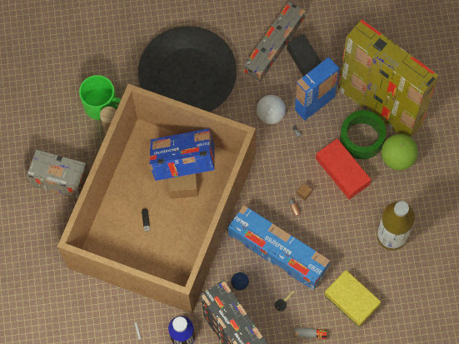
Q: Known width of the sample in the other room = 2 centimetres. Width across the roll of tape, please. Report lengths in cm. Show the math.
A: Depth ≈ 306.5 cm
Edge pixels: (340, 135), (385, 135)
Size in the image = 385 − 340 = 45 px
Focal length ≈ 1350 px
True size = depth × size in the image ÷ focal length = 306.5 × 45 ÷ 1350 = 10.2 cm
